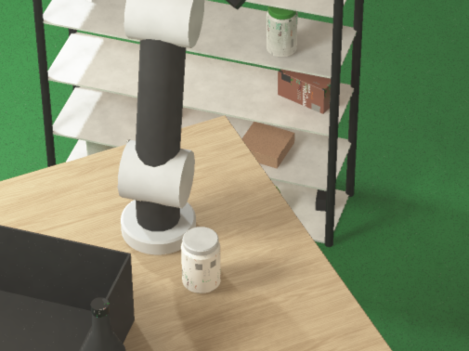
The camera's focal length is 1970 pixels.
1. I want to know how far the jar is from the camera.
around 11.8 feet
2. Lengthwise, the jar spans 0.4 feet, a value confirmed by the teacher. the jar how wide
around 0.2 feet
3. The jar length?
0.4 feet
